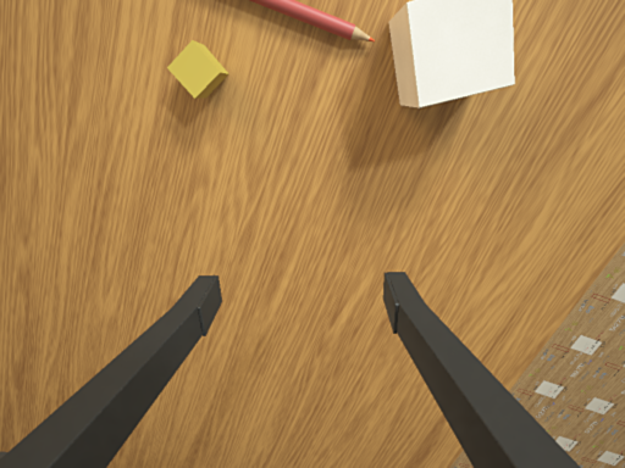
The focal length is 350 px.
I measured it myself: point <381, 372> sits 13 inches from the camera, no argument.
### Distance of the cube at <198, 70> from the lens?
8.5 inches

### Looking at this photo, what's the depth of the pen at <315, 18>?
8.5 inches

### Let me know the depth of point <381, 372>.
13 inches

